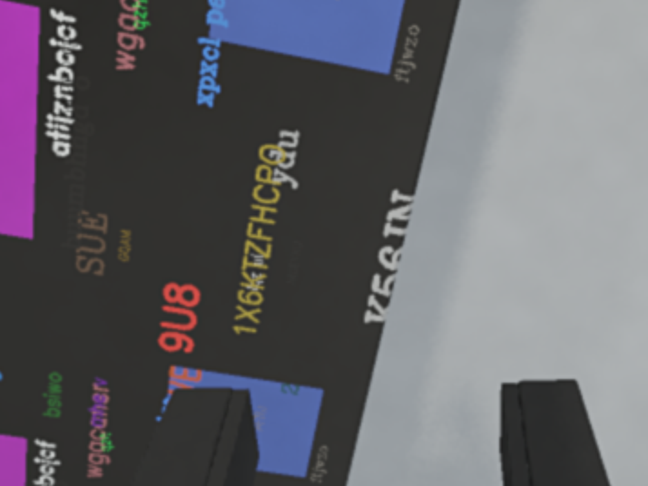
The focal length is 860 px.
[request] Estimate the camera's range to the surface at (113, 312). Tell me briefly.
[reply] It's 44.9 centimetres away.
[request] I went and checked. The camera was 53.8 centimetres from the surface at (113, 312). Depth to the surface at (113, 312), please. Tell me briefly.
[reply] It's 53.8 centimetres.
